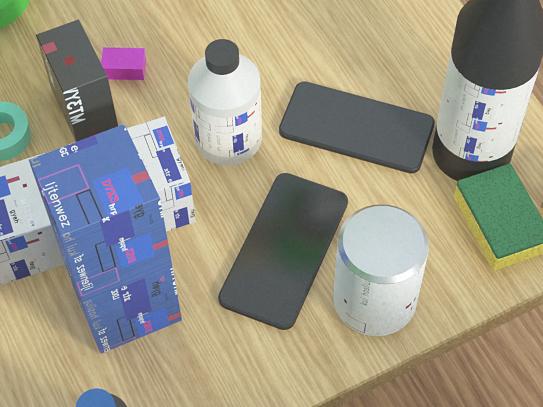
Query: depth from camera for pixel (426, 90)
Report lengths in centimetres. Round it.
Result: Seen from the camera, pixel (426, 90) lies at a depth of 116 centimeters.
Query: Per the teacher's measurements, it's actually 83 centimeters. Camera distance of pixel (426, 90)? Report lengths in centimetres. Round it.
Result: The z-distance from the camera to pixel (426, 90) is 83 centimeters.
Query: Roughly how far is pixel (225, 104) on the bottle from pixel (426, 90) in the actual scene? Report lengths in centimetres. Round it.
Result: In the real scene, pixel (225, 104) on the bottle and pixel (426, 90) are separated by 17 centimeters, point to point.
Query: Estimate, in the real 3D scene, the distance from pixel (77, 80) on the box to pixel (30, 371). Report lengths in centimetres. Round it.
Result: The 3D distance between pixel (77, 80) on the box and pixel (30, 371) comes to 19 centimeters.
